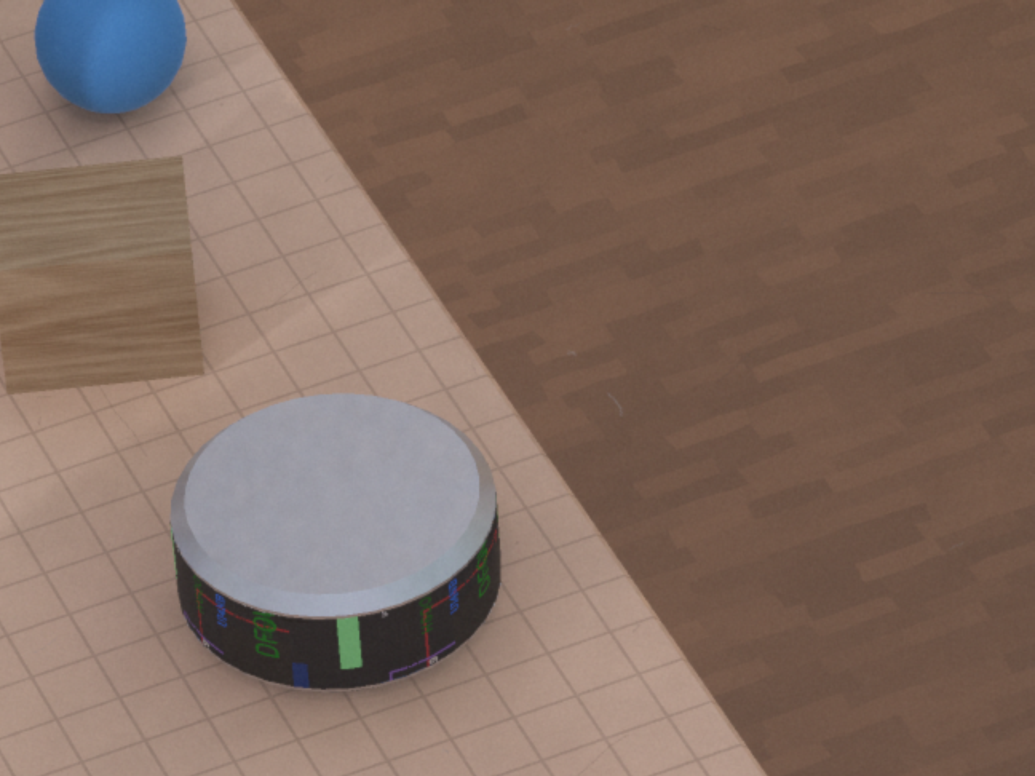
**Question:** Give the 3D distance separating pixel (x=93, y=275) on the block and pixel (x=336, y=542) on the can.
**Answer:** Straight line: 0.12 m.

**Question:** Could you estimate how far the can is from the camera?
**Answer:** Estimated at 2.03 m.

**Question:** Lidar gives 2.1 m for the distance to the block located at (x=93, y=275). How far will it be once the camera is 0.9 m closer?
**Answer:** Going by the figure you gave, it's 1.2 m.

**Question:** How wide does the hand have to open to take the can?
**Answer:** 0.08 m

